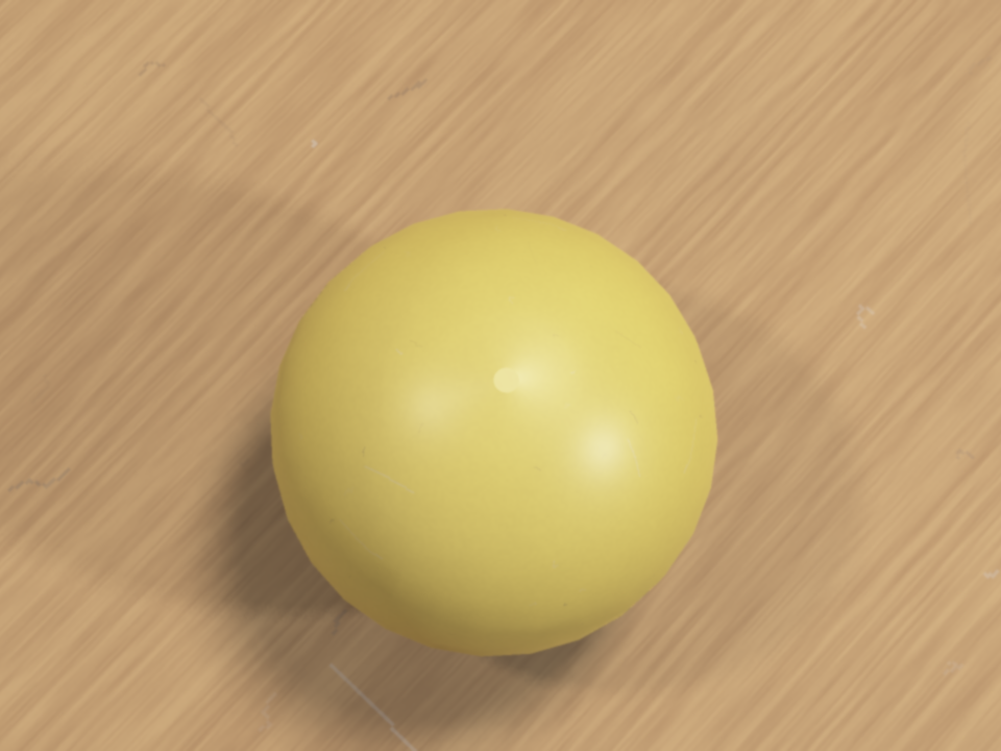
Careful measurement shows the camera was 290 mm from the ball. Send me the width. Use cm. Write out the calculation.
Depth = 29.0 cm (your figure)
Opposite edges: (280, 493), (706, 371)
Size in pixels = sqrt((706 - 280)^2 + (493 - 371)^2) = 443 px
Focal length: about 2160 px
Real size = depth * size in pixels / focal length = 29.0 * 443 / 2160 = 5.9 cm
